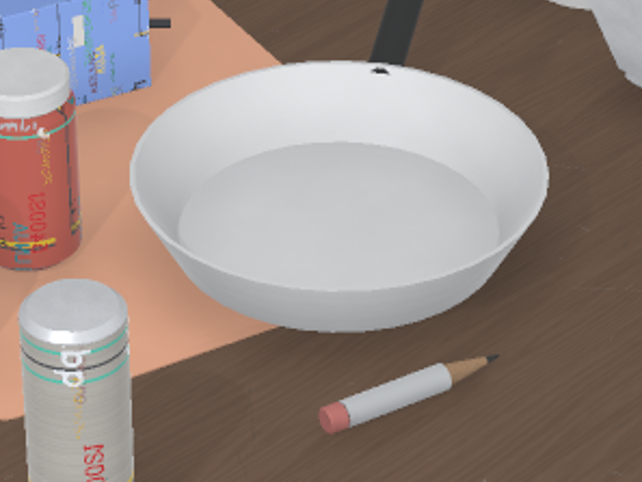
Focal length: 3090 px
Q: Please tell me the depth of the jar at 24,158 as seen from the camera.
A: Roughly 1.71 m.
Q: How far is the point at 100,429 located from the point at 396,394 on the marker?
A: Roughly 0.2 m.
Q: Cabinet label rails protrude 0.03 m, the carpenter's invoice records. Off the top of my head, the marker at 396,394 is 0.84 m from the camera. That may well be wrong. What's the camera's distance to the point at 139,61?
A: Roughly 1.91 m.
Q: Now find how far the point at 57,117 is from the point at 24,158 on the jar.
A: Roughly 0.03 m.
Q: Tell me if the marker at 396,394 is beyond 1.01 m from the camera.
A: Yes.
